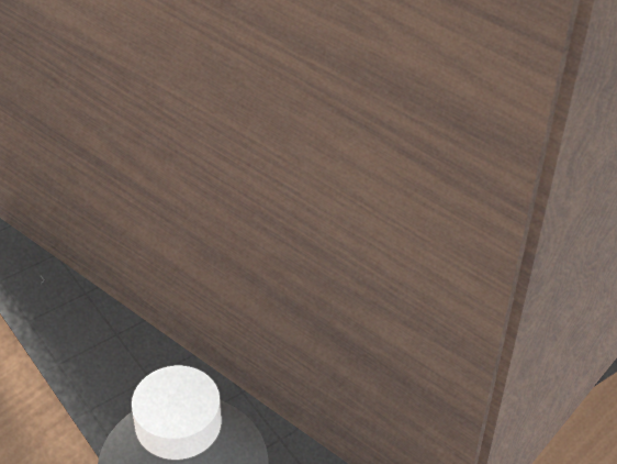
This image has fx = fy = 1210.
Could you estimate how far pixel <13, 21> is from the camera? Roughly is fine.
52 cm
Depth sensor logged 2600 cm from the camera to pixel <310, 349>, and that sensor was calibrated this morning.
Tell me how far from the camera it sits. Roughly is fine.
2600 cm can't be right. It looks like about 51 cm.
